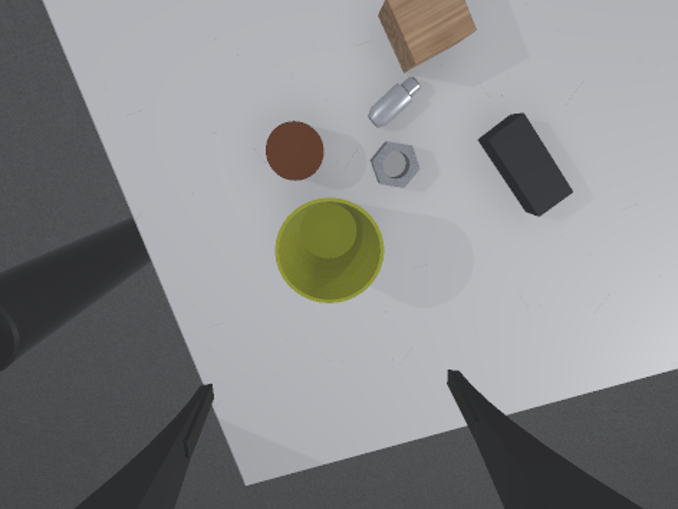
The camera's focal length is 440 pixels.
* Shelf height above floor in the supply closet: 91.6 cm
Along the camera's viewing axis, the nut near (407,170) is 40.1 cm out.
